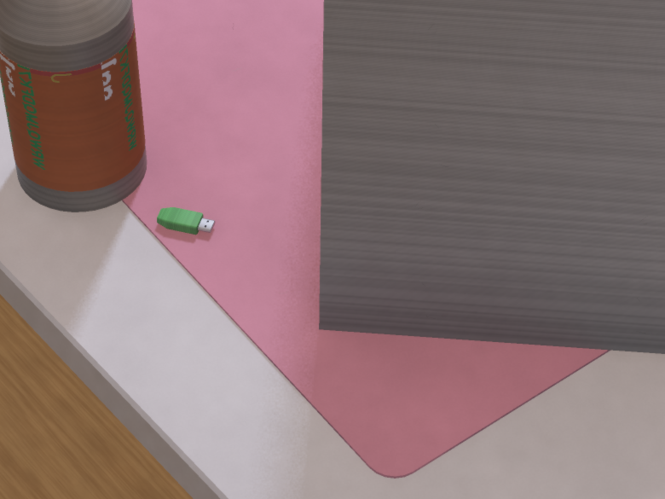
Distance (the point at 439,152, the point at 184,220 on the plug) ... 0.182 m
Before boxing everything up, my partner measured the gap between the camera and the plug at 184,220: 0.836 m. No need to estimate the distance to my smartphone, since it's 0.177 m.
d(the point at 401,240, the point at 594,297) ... 0.096 m
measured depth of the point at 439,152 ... 0.704 m
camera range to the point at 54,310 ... 0.803 m
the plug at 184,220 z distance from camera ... 0.836 m
